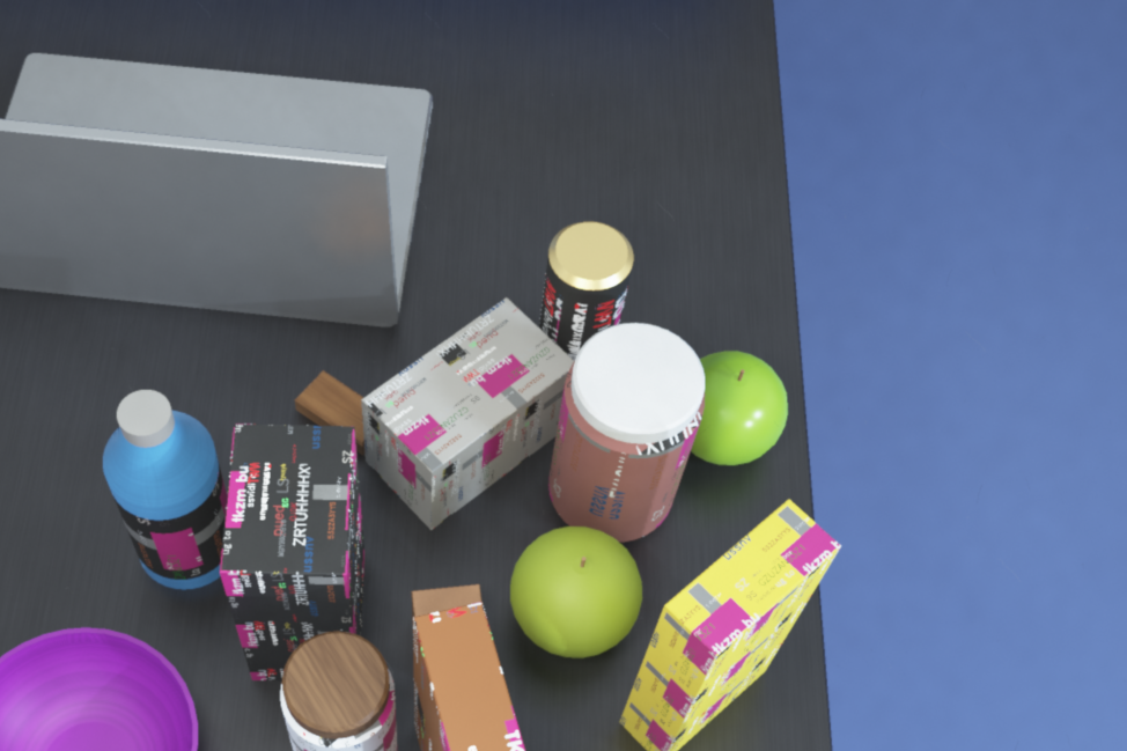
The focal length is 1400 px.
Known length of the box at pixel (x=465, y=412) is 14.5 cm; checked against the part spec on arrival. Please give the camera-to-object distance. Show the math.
Actual span ~ 14.5 cm, as given
Edges: (380, 476), (556, 344)
Apparent span = sqrt((556 - 380)**2 + (476 - 344)**2) = 220 px
Distance = focal length * actual span / apparent span = 1400 * 14.5 / 220 = 92.3 cm
